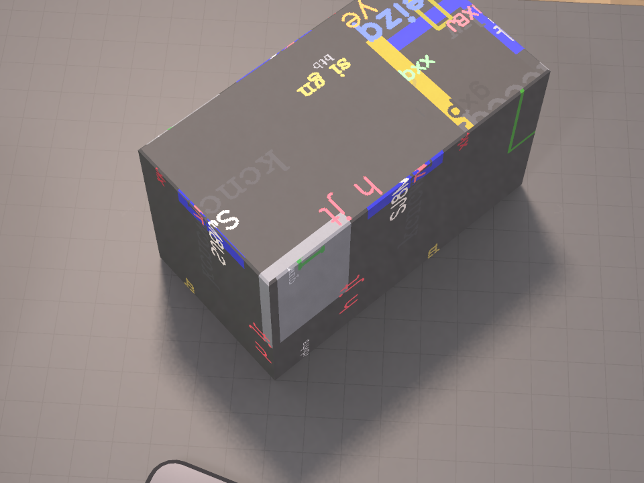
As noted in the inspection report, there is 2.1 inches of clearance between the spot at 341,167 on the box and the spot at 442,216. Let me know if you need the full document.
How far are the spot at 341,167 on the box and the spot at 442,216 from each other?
2.1 inches
